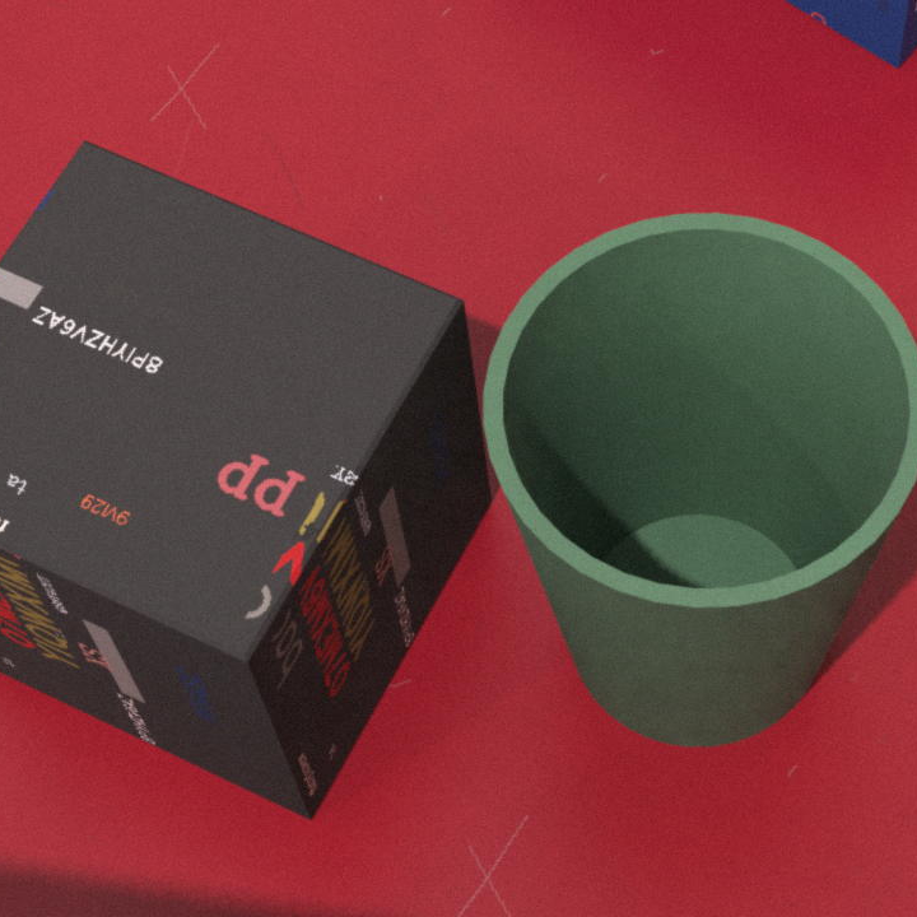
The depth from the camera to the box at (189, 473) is 37.2 centimeters.
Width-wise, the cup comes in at 6.6 centimeters.
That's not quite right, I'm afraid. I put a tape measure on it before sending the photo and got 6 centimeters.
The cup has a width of 6 centimeters.
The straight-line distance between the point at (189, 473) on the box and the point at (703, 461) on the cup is 9.3 centimeters.
